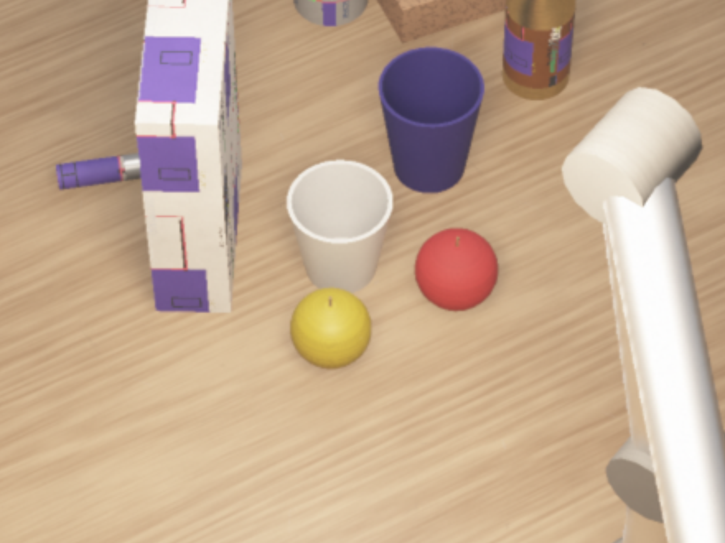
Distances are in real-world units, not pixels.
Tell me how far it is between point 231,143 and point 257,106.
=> Approx. 0.17 m.
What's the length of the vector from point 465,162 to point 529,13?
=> Approx. 0.13 m.
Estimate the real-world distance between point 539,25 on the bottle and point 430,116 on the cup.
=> Approx. 0.12 m.
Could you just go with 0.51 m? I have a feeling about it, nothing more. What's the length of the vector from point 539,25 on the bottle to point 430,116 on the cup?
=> Approx. 0.12 m.
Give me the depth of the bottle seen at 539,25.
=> Approx. 2.17 m.
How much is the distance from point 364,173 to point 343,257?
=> Approx. 0.07 m.
